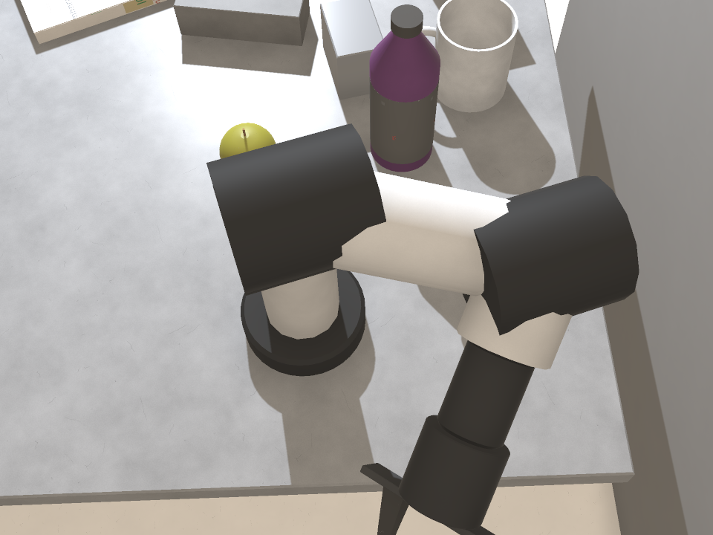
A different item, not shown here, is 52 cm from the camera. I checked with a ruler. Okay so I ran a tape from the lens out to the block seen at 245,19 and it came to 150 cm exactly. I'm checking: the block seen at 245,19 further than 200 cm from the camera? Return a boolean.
false
